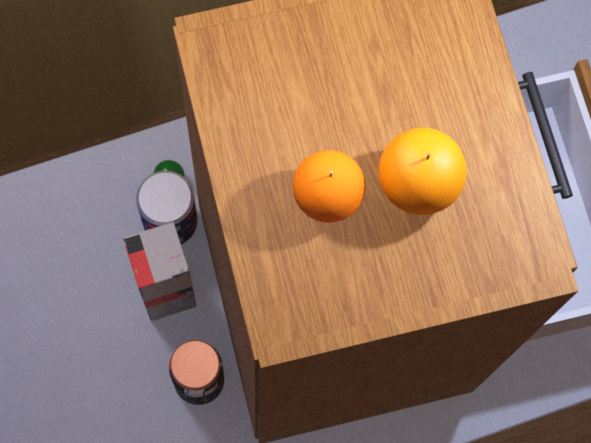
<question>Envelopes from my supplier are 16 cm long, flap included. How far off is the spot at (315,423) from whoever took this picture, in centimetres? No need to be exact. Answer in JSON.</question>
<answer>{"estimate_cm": 158}</answer>
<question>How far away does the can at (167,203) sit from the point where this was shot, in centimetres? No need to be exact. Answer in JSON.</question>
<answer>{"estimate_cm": 162}</answer>
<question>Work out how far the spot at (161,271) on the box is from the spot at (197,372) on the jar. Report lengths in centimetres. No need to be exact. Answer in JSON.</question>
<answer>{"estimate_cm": 14}</answer>
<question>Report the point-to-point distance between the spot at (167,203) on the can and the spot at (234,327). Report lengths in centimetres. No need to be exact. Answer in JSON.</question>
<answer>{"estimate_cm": 26}</answer>
